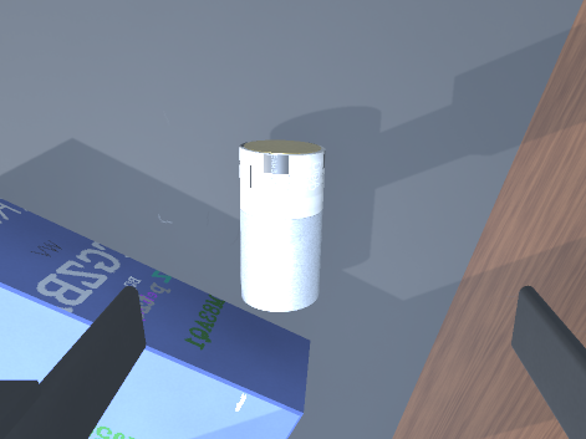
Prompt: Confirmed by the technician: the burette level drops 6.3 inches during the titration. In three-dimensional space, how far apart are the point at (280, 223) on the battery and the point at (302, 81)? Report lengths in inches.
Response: approx. 1.9 inches

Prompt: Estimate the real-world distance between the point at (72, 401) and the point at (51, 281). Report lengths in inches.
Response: approx. 2.8 inches

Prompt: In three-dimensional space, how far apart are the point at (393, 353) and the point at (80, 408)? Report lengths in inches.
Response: approx. 4.8 inches

